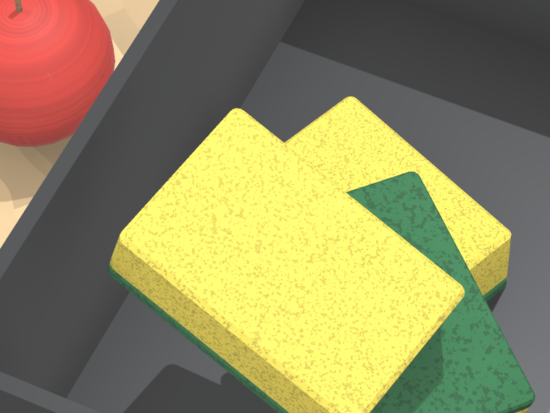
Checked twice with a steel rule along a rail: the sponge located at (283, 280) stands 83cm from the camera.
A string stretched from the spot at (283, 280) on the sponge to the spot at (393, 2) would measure 24cm.
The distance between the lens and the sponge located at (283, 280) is 83cm.
